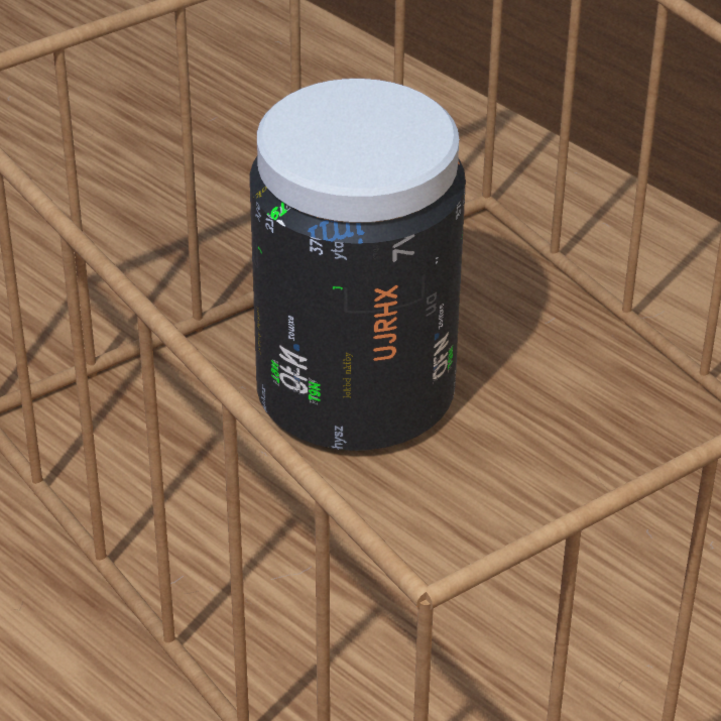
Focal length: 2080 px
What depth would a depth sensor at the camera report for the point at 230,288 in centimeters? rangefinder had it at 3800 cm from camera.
I think there's been a mix-up: it looks like 87.6 cm, not 3800 cm.
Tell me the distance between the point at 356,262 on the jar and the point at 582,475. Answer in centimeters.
13 cm
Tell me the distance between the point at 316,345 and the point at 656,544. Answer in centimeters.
14.5 cm
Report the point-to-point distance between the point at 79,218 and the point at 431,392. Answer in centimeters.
14.7 cm
